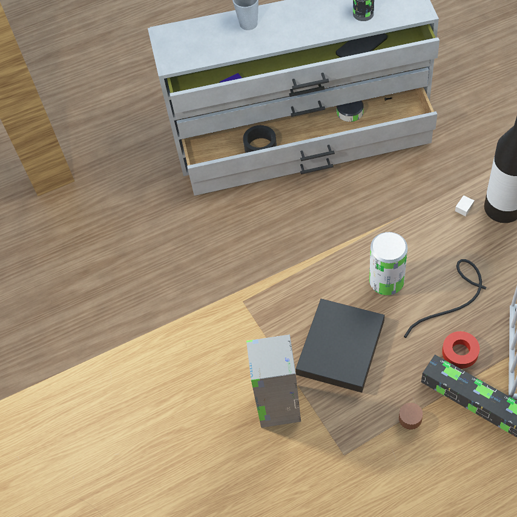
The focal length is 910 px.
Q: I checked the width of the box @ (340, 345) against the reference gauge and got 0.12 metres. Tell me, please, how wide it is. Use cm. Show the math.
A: Real span = 12.0 cm, as given
Answer: 12.0 cm
